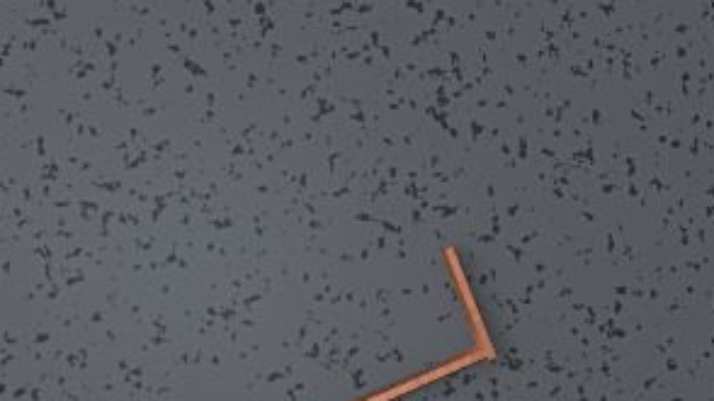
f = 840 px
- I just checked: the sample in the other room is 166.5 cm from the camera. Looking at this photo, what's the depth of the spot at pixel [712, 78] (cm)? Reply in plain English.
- The distance from the camera to the spot at pixel [712, 78] is 23.7 cm.
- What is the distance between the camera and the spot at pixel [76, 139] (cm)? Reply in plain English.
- Along the camera's viewing axis, the spot at pixel [76, 139] is 19.9 cm out.
